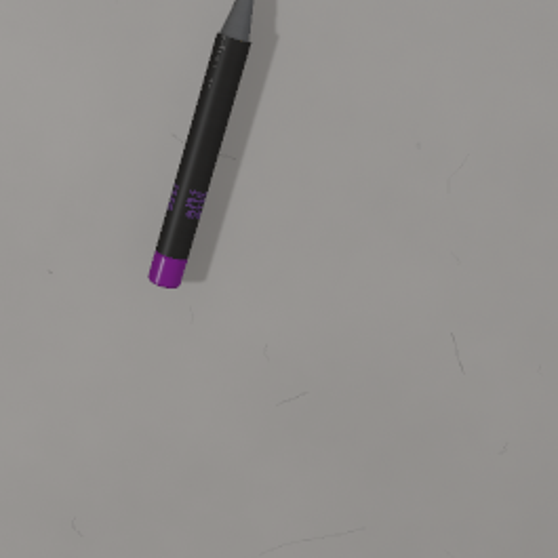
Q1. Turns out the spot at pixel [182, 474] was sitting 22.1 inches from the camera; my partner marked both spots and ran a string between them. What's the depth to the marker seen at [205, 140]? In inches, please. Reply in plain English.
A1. Depth: 19.6 inches.

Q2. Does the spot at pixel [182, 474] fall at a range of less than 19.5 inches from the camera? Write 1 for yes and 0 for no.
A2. 0

